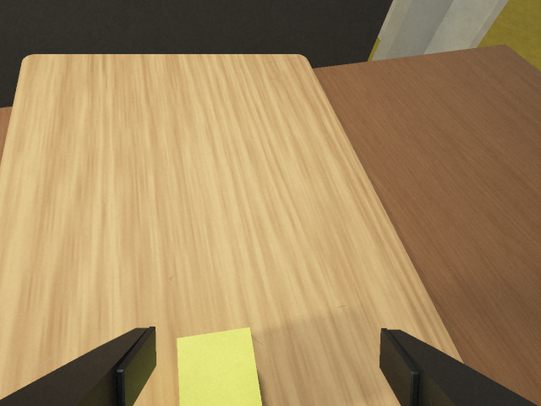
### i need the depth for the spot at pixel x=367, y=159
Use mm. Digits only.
318

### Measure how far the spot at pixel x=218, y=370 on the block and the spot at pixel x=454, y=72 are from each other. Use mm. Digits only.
436

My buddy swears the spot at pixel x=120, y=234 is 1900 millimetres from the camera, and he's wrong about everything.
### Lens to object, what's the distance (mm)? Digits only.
235

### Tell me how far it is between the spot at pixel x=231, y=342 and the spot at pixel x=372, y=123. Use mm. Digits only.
260

